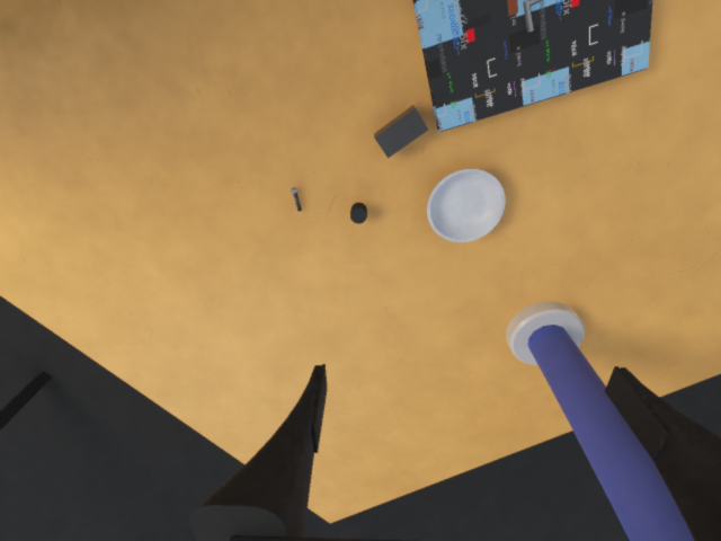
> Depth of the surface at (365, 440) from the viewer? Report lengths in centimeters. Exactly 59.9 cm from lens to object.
That's 59.9 cm.
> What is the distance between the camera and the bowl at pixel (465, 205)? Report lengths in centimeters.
Depth: 39.5 cm.
